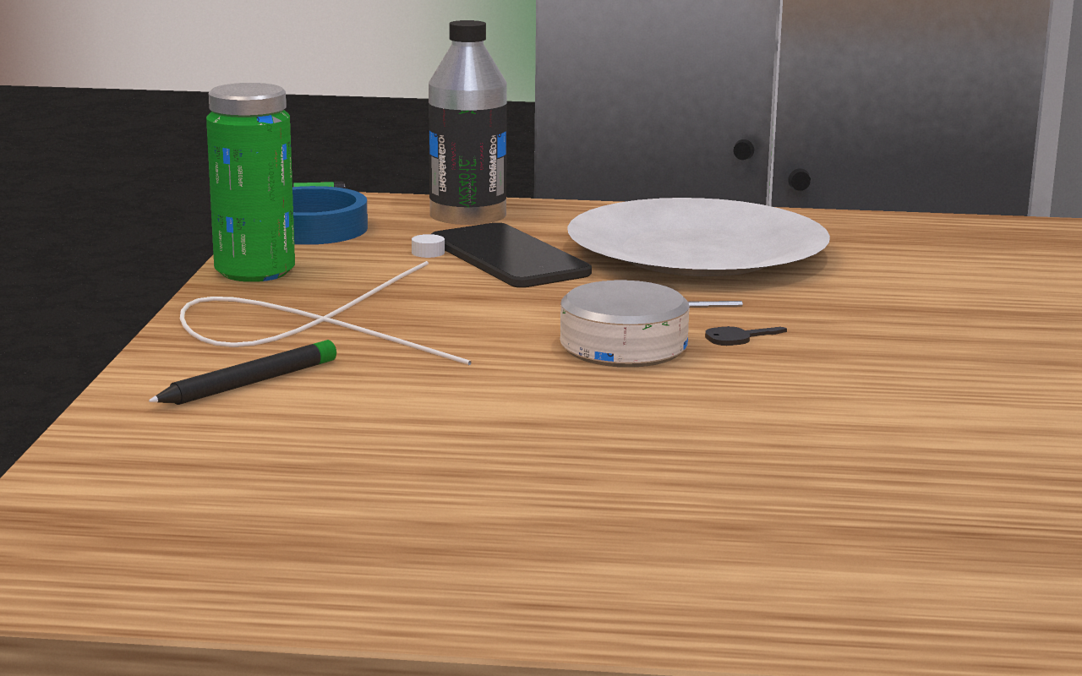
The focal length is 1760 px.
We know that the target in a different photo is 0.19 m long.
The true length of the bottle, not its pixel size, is 0.17 m.
